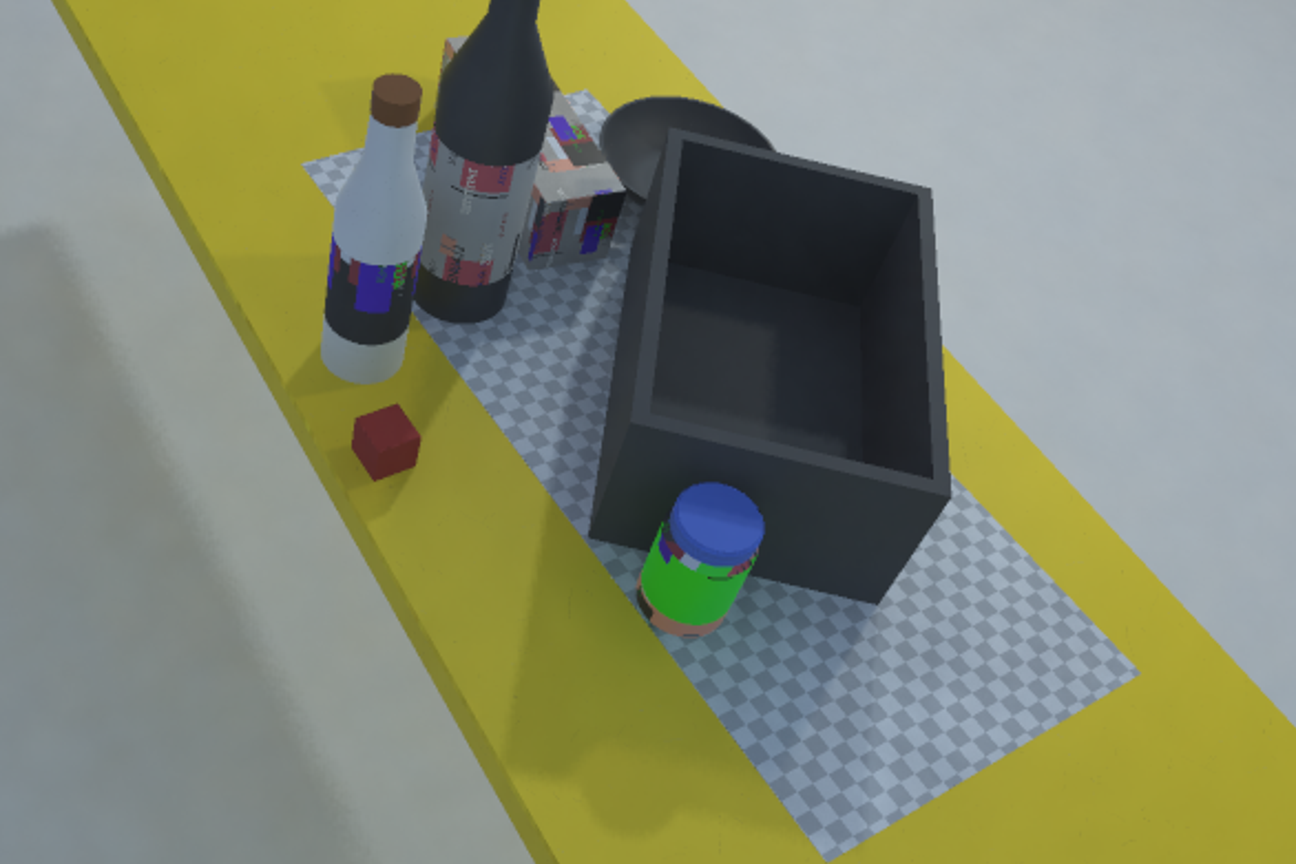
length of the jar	10.3 centimetres.
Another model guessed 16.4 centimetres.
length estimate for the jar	10.3 centimetres.
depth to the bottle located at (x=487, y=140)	92.2 centimetres.
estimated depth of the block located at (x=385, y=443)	92.8 centimetres.
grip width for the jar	5.5 centimetres.
